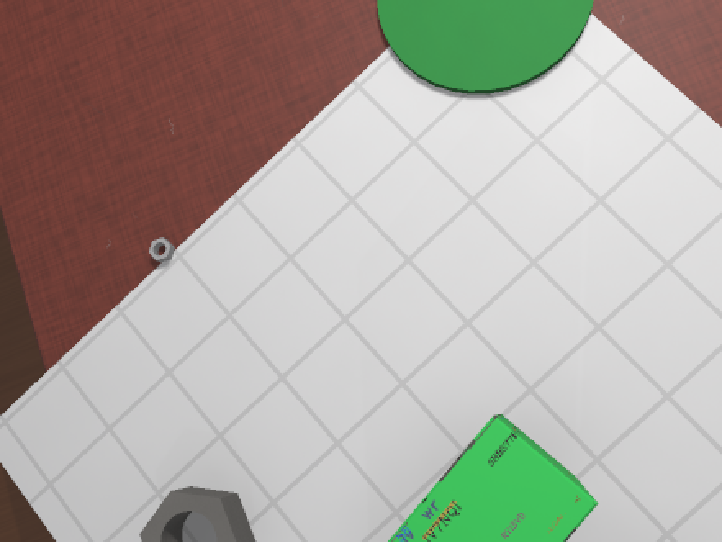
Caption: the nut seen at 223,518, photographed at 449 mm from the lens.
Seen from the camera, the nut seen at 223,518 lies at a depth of 449 mm.
